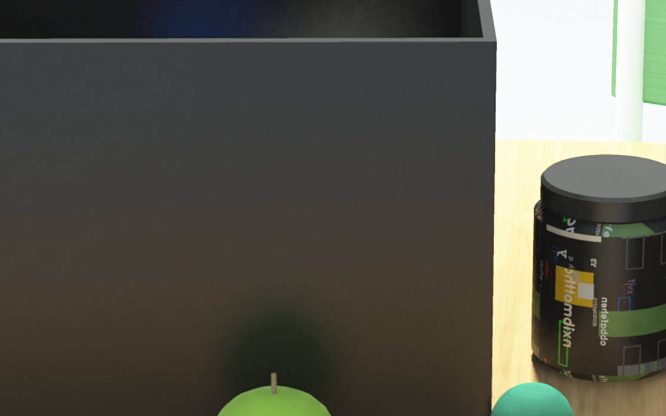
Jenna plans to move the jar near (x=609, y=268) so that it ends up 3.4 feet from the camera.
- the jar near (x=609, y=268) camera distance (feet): 5.3
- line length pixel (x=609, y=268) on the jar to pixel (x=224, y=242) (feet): 0.7
